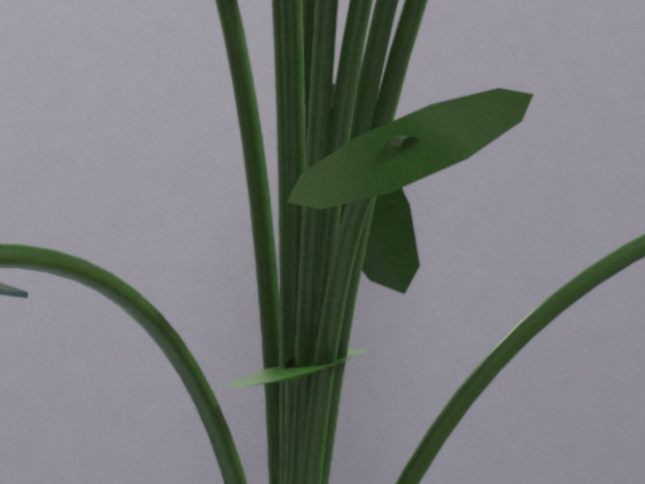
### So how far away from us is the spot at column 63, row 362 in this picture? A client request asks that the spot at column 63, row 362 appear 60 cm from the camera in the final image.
Somewhere near 382 cm.

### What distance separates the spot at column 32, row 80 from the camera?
Maybe 376 cm.

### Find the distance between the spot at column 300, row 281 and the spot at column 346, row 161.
My estimate is 4 cm.

